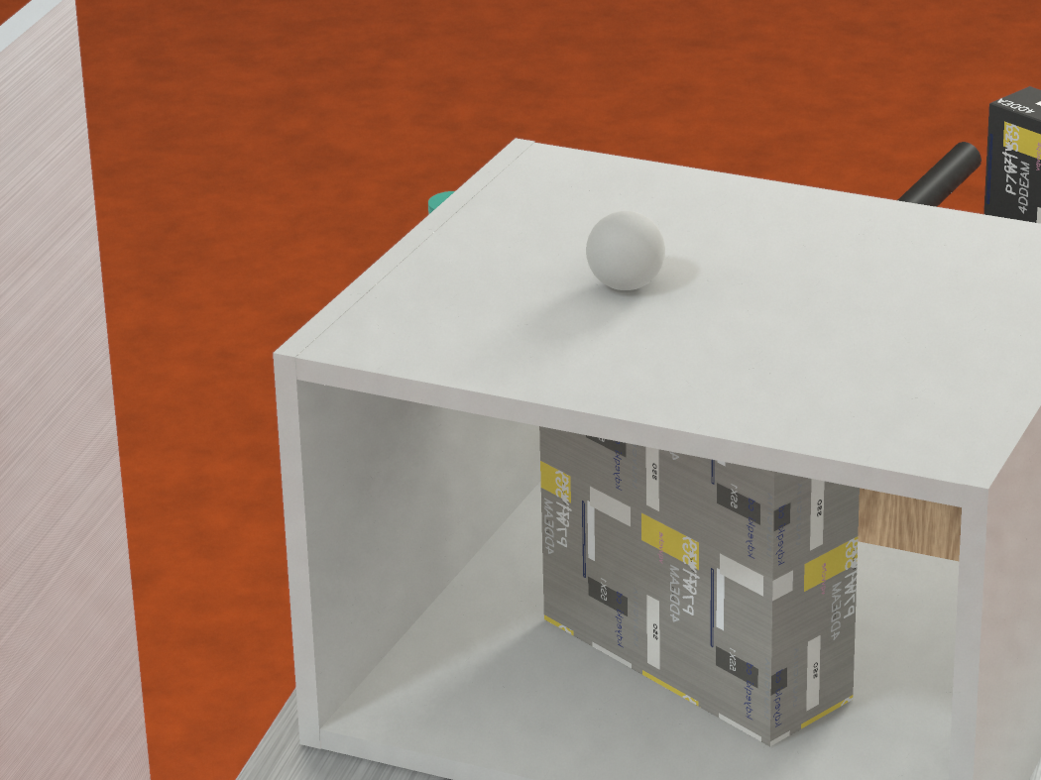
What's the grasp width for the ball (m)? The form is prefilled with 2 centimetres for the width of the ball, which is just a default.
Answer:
0.04 meters or so.
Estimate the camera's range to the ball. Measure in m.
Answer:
That's 1.53 meters.
